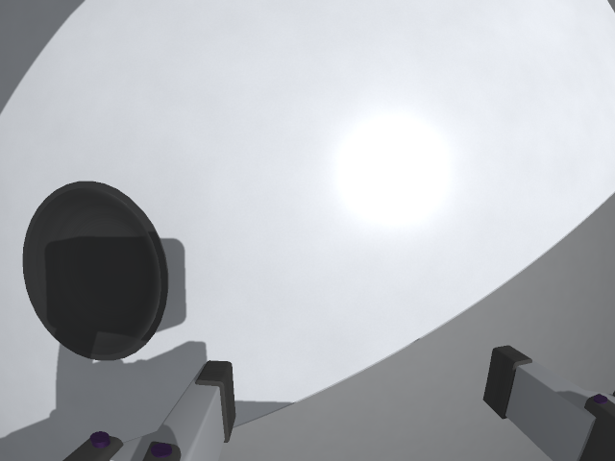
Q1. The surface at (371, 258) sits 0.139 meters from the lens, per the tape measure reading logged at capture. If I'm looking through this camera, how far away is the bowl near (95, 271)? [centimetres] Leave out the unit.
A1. 13

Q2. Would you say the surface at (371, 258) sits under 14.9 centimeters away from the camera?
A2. yes

